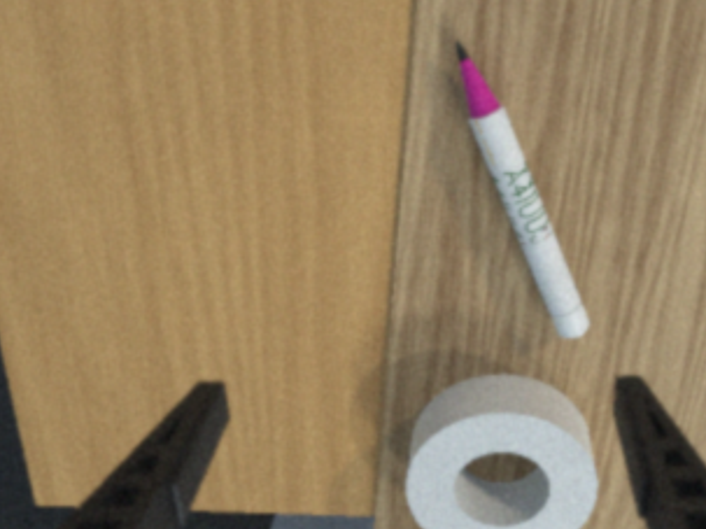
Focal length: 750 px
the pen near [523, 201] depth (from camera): 0.213 m
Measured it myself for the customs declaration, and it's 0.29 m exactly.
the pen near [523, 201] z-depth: 0.29 m
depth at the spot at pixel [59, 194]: 0.34 m
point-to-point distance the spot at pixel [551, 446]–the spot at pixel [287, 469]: 0.134 m
